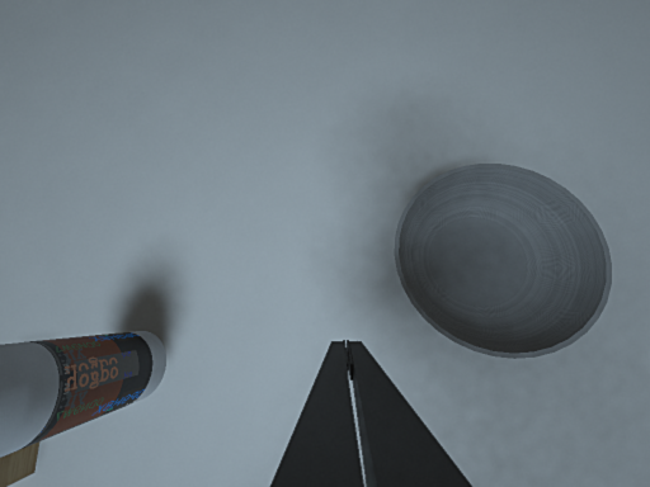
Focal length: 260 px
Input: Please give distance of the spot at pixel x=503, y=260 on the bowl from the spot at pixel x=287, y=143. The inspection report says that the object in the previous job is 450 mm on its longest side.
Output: 213 mm.
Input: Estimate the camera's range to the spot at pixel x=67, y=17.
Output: 356 mm.
